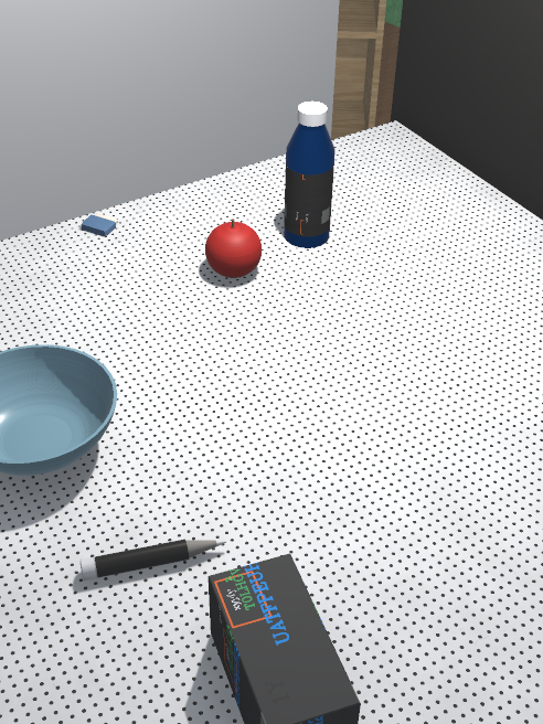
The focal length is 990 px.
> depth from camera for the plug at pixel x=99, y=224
112.5 centimeters
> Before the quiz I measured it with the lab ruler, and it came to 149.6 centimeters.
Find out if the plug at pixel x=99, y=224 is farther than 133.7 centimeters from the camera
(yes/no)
yes
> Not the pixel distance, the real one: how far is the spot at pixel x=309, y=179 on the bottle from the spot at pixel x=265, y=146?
58.1 centimeters
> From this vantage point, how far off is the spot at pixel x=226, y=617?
87.5 centimeters
